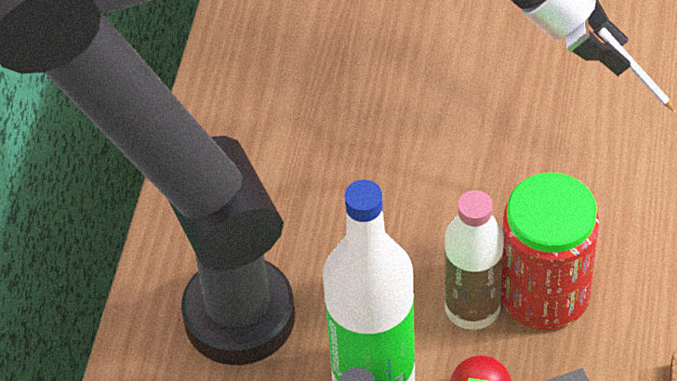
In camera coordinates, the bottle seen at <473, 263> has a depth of 1.68 m.
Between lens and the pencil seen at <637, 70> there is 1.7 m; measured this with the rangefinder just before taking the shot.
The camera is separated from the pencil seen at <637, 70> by 1.7 m.
